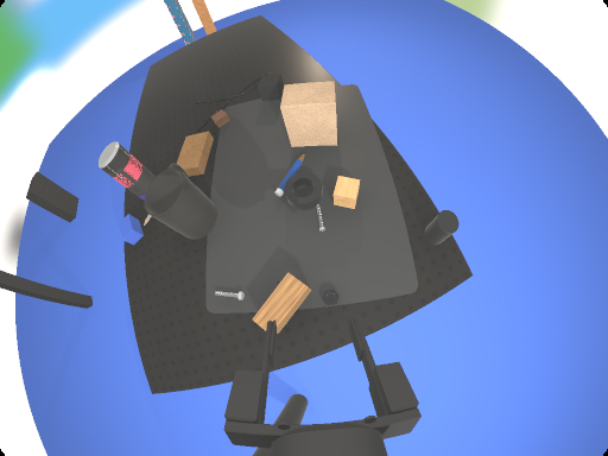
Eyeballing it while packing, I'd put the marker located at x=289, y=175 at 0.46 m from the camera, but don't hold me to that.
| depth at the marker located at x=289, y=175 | 0.35 m. |
